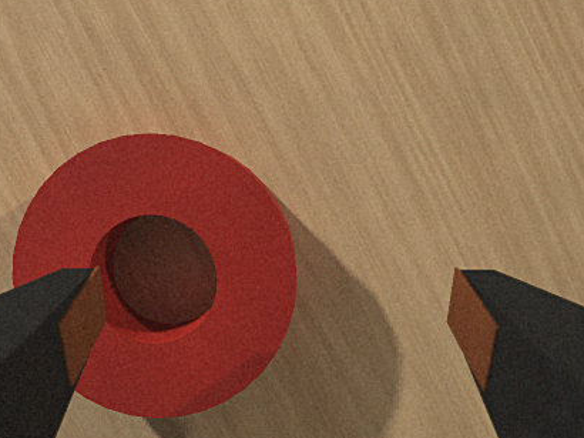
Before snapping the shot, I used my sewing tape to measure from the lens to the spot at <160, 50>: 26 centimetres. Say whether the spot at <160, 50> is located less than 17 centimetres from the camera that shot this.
no

